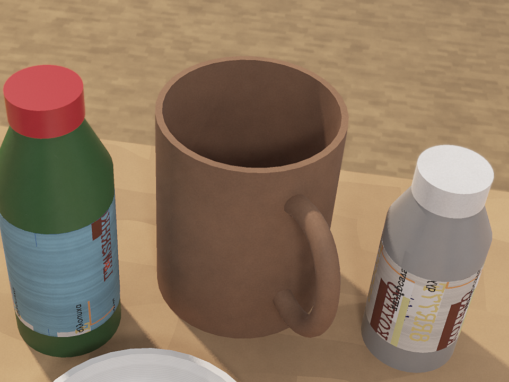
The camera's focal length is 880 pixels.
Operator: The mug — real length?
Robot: Roughly 5.2 inches
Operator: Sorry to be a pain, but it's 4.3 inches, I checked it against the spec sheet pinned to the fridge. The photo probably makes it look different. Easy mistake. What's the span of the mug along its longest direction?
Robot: 4.3 inches
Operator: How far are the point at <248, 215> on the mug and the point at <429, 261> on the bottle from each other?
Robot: Roughly 2.5 inches
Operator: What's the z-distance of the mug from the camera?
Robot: Roughly 11.9 inches
